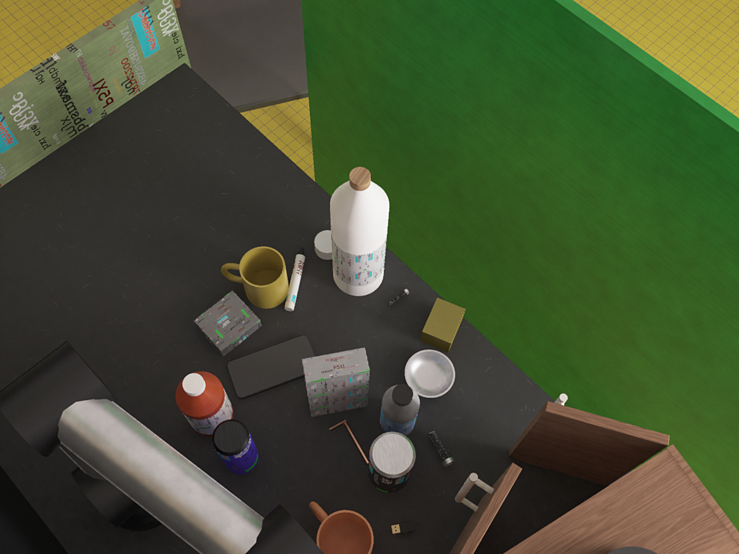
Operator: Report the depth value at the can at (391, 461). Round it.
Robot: 112 centimetres
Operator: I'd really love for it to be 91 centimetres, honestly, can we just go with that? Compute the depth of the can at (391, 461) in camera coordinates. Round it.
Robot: 112 centimetres
